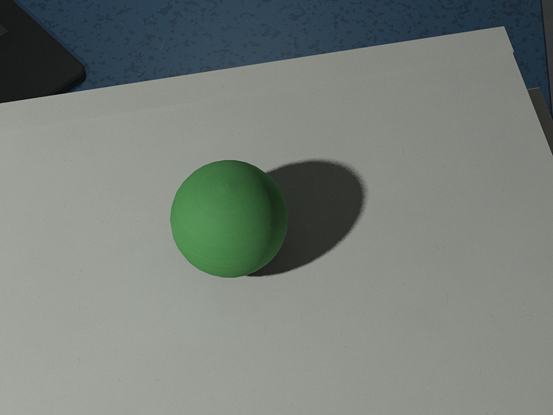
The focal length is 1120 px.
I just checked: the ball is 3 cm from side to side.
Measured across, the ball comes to 3 cm.
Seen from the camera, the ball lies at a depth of 28 cm.
